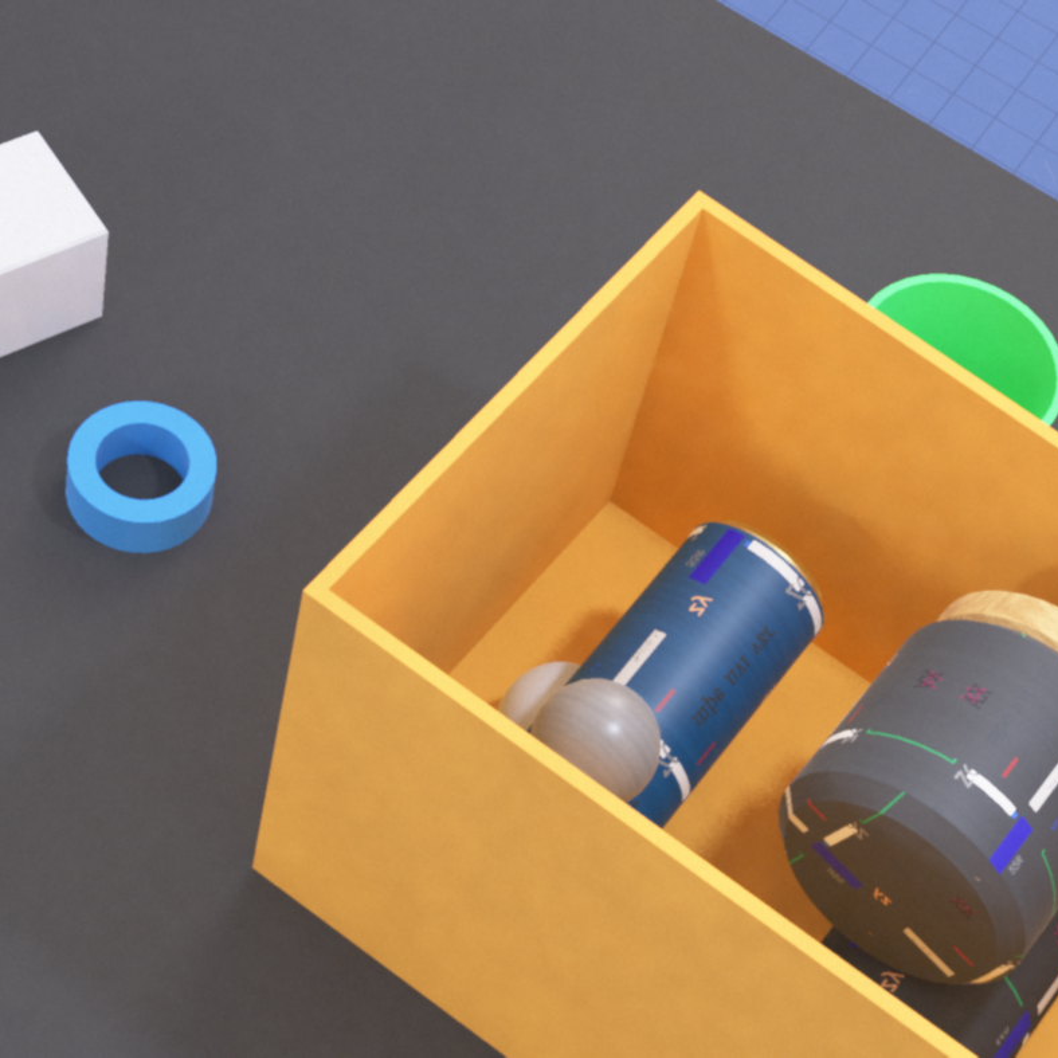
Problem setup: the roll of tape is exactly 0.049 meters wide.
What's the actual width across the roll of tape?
0.049 meters.
